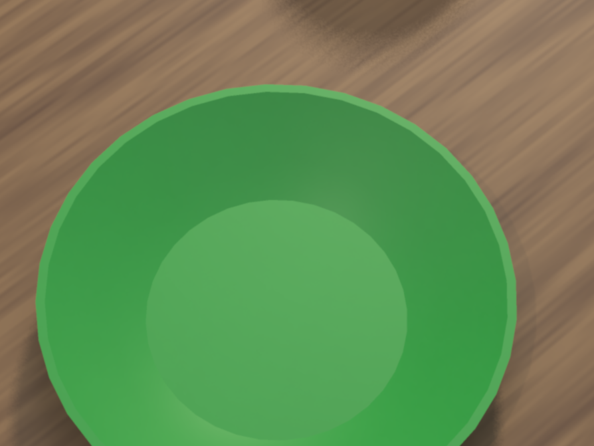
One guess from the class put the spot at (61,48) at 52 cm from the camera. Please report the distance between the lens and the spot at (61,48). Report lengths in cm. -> About 64.2 cm.
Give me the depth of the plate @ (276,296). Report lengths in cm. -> About 59.4 cm.
